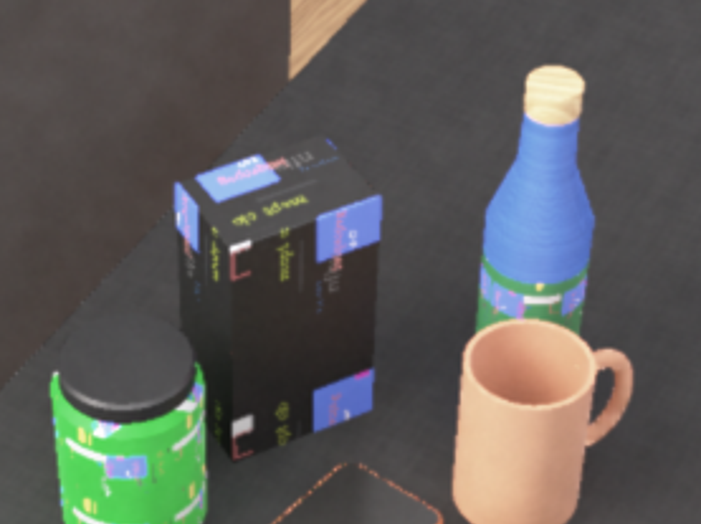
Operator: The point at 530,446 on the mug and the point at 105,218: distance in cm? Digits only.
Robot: 70
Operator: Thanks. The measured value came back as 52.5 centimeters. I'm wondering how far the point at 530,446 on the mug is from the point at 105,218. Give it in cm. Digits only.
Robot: 52.5
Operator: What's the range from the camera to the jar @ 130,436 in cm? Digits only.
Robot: 84.7
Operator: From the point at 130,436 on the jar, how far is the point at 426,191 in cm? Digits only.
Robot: 29.5
